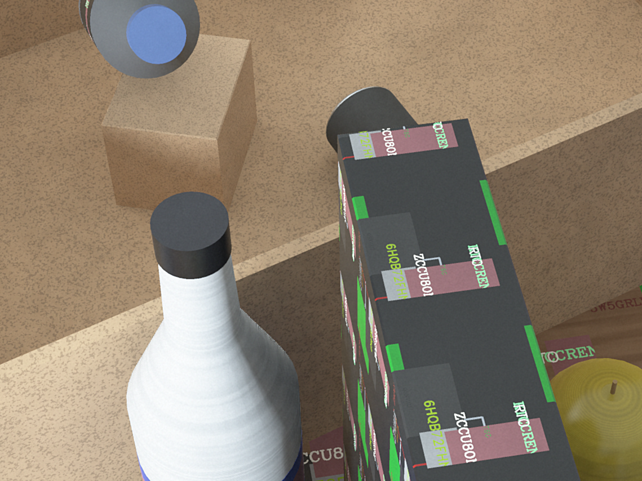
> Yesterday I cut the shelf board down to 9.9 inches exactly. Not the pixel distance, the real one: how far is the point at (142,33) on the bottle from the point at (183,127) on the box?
approximately 5.7 inches
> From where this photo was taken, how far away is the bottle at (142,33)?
approximately 30.2 inches
